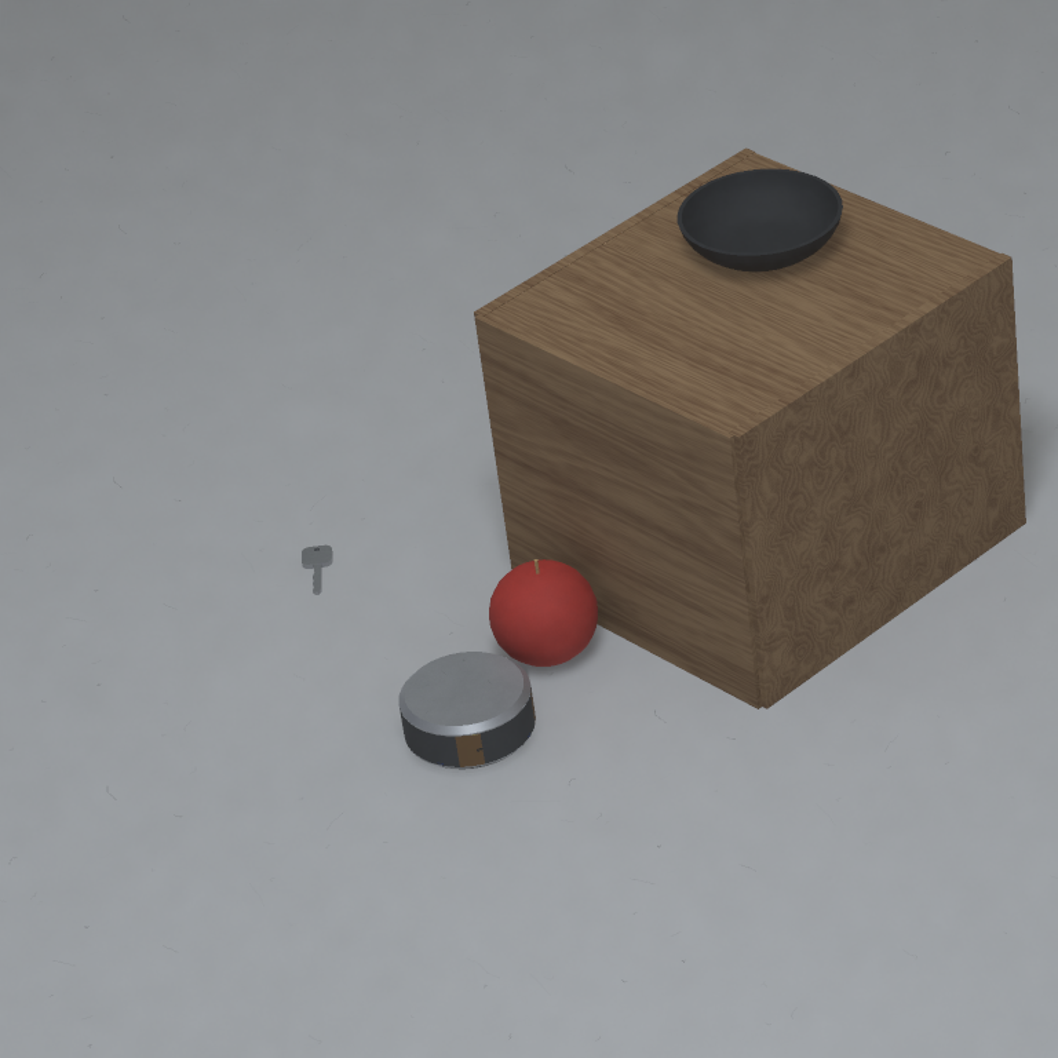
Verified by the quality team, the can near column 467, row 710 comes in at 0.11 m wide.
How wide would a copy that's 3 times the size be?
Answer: 0.33 m
